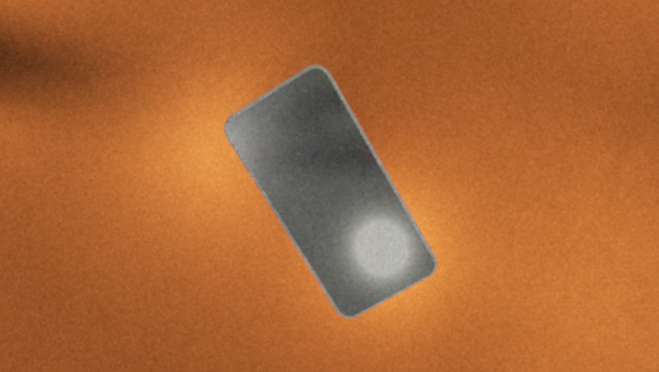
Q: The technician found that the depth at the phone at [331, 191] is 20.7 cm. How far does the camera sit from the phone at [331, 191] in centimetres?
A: 20.7 cm.
